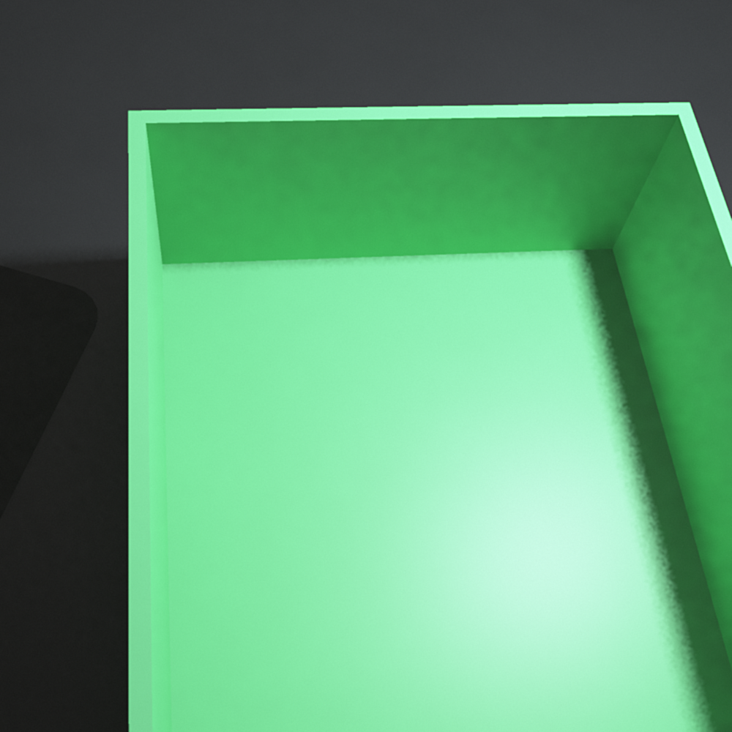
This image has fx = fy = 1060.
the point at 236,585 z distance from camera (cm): 38.3
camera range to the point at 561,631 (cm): 38.6
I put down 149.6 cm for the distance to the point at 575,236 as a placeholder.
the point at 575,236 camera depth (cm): 46.8
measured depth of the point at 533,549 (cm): 40.1
